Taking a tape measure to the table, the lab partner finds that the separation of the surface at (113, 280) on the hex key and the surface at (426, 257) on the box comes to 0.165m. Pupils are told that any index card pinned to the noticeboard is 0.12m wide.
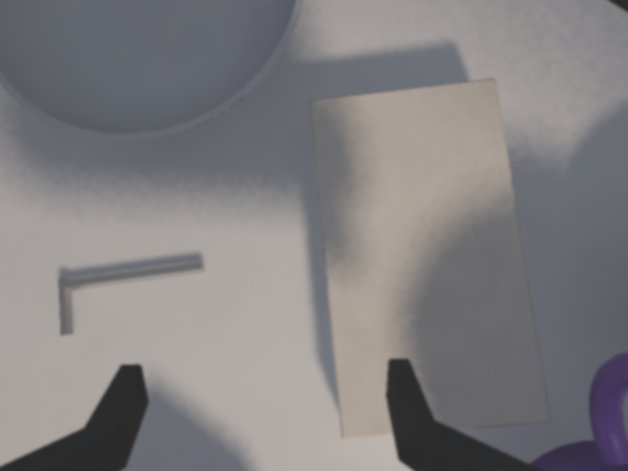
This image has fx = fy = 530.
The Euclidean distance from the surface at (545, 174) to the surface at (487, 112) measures 0.056m.
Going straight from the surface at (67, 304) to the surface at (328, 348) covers 0.142m.
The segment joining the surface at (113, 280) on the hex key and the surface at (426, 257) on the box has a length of 0.165m.
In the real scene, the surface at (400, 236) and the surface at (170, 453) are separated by 0.163m, point to point.
